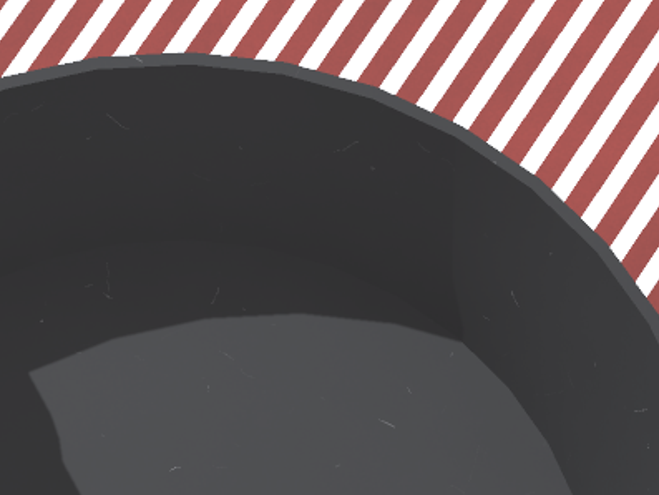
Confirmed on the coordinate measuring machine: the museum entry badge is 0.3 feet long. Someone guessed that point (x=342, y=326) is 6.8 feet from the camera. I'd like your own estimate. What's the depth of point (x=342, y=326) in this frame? ~5.5 feet
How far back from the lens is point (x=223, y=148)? ~5.4 feet
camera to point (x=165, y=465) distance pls ~5.4 feet
